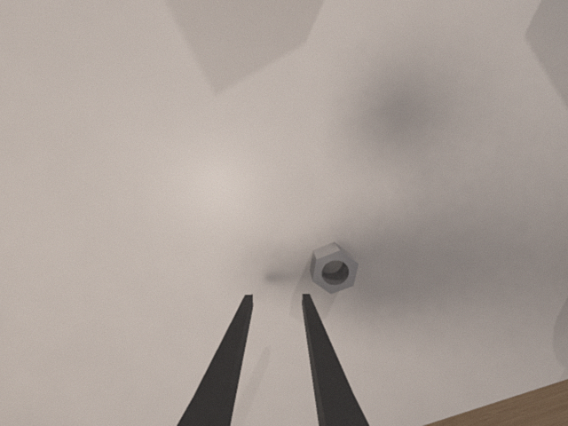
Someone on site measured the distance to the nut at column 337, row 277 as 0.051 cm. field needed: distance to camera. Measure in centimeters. Roughly 13.2 cm. The 0.051 cm figure must have the wrong number or unit.
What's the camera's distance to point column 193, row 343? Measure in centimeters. It's about 15.1 cm away.
